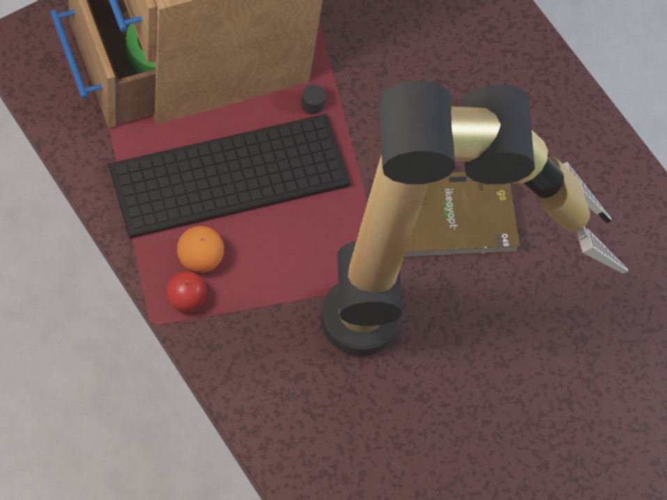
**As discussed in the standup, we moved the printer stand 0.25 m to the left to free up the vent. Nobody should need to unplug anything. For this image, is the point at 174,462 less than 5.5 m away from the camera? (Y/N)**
Y

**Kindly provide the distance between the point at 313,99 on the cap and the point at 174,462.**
Roughly 0.95 m

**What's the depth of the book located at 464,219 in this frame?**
Roughly 3.05 m

